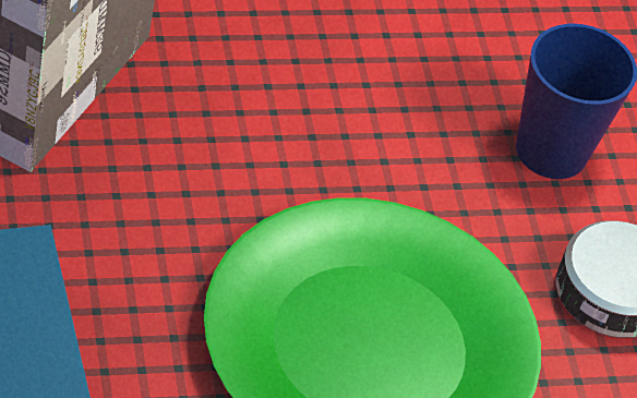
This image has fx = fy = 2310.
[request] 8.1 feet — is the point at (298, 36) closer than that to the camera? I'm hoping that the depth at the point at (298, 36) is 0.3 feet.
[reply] yes
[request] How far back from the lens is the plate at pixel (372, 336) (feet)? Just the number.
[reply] 5.3
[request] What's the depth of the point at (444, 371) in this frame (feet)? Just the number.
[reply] 5.2
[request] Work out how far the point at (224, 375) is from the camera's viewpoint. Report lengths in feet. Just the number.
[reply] 5.1
